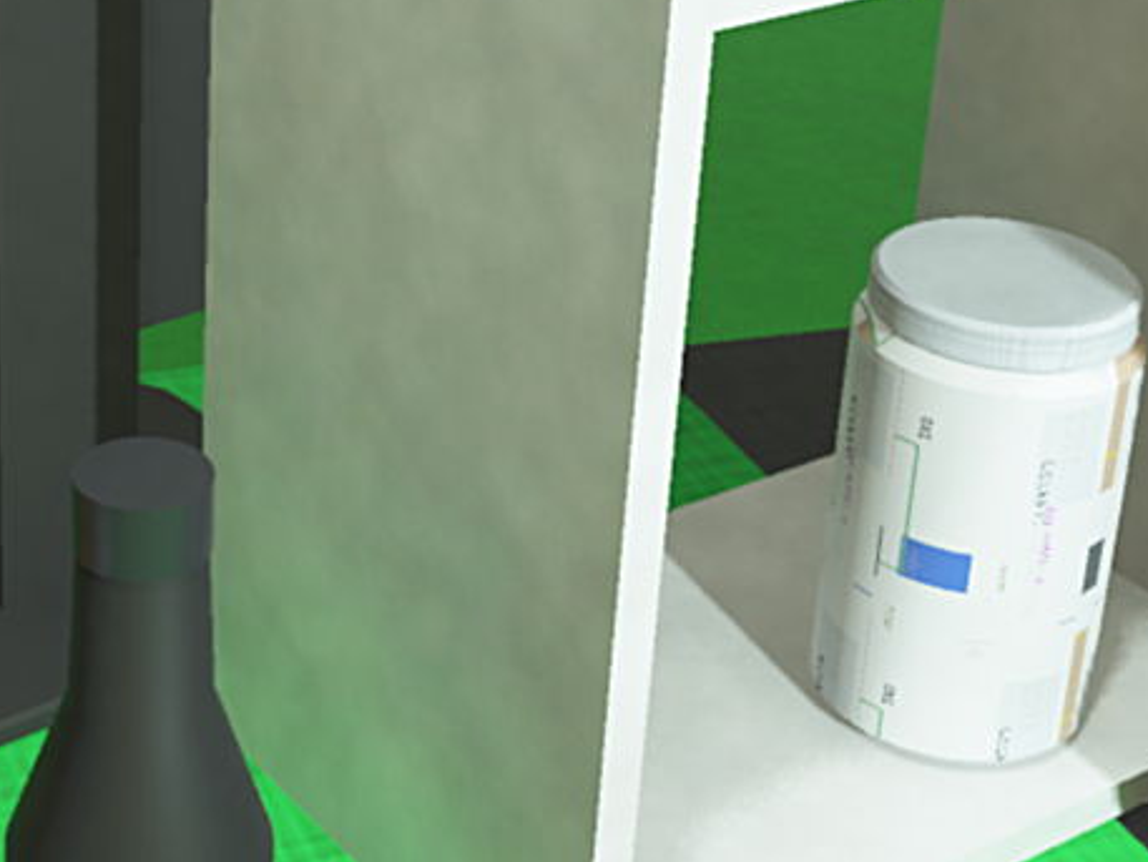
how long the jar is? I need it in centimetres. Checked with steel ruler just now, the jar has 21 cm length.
The true length of the jar, not its pixel size, is 21 cm.
